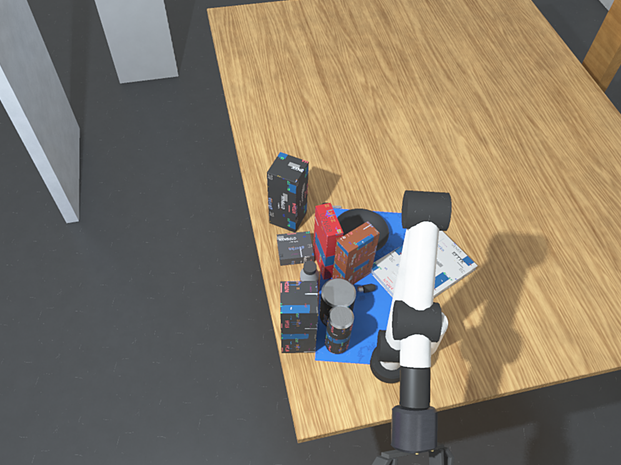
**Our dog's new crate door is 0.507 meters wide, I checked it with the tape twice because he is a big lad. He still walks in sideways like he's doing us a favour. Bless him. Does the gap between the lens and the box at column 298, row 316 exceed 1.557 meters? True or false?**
False.

